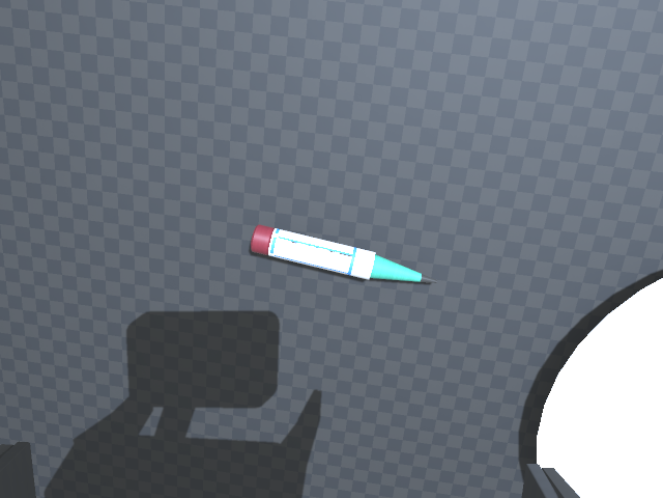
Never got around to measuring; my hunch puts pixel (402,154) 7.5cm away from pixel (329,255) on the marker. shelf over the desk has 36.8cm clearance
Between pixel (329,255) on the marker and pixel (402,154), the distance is 6.6cm.
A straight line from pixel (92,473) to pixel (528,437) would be 29cm long.
